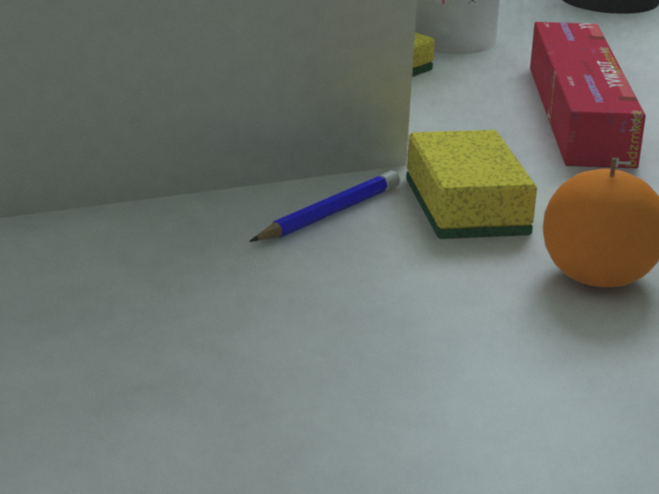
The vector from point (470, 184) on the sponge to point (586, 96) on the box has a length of 163 mm.
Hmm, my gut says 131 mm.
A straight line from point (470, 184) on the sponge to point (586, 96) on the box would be 163 mm long.
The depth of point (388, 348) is 747 mm.
